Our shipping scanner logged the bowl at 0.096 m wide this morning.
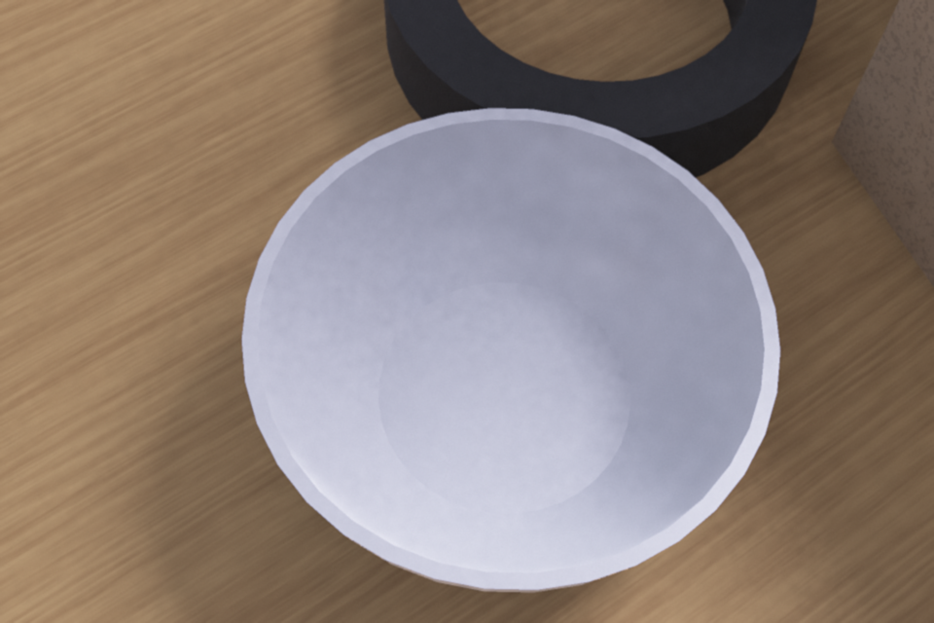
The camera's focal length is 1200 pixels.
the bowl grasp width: 0.096 m
